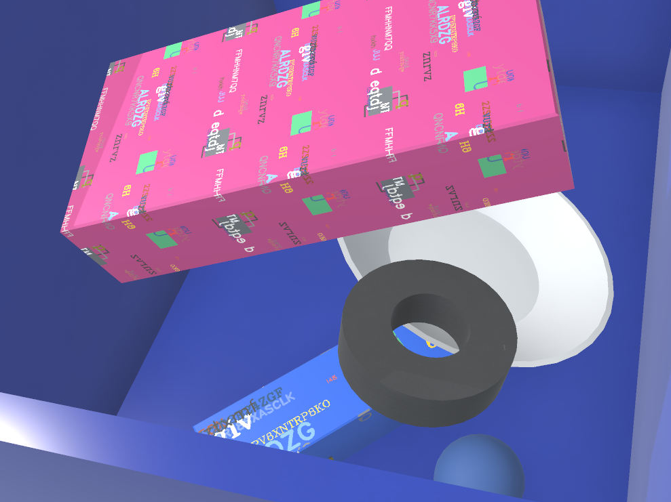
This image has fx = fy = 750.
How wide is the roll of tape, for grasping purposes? 6.7 centimeters
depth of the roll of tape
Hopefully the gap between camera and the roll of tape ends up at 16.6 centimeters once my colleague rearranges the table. 27.7 centimeters
